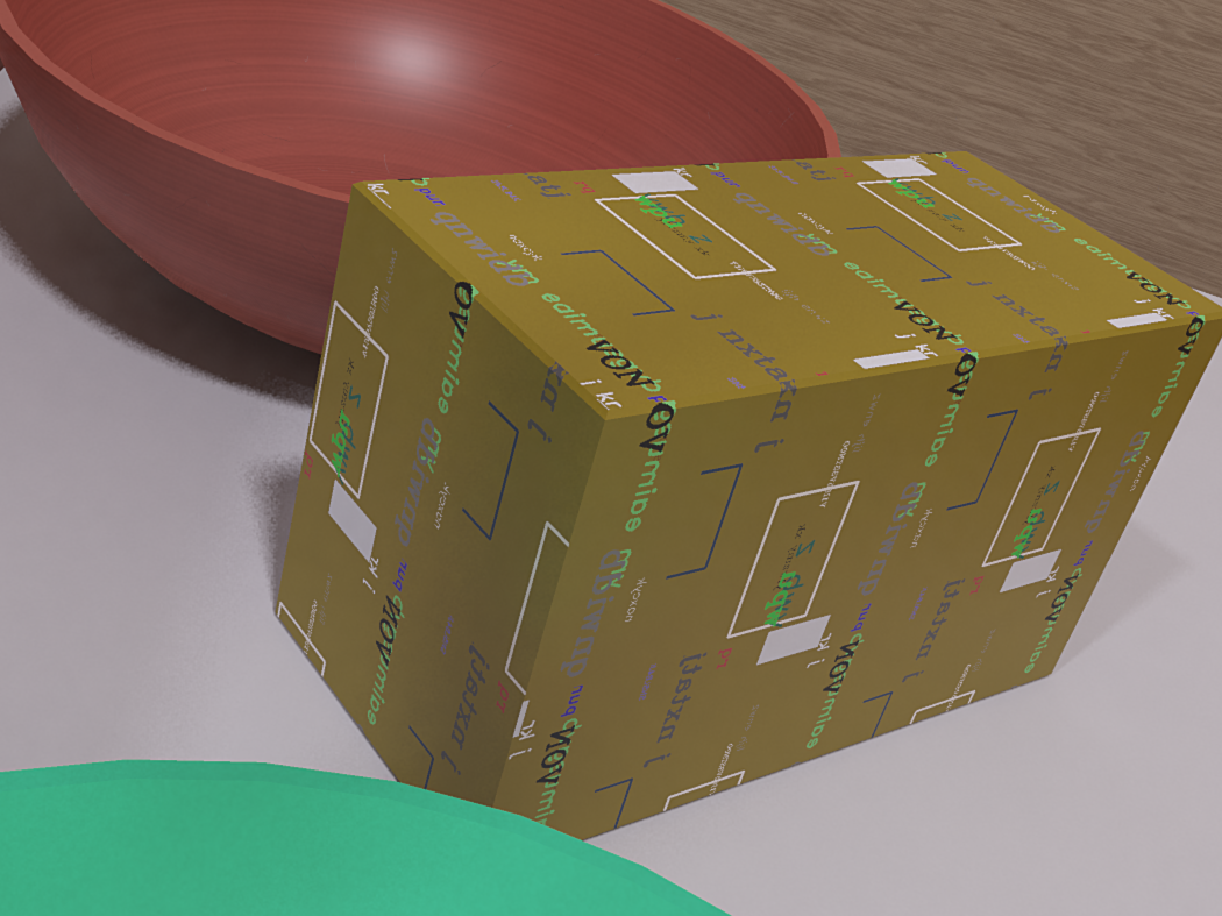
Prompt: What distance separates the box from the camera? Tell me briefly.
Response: 203 mm, roughly.

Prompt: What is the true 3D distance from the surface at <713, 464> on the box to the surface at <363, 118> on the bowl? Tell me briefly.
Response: It comes to 235 mm.

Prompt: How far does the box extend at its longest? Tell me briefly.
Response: 142 mm end to end.

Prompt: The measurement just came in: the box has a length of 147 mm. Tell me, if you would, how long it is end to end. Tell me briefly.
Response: You said it's 147 mm.

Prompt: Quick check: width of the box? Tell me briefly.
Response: 100 mm

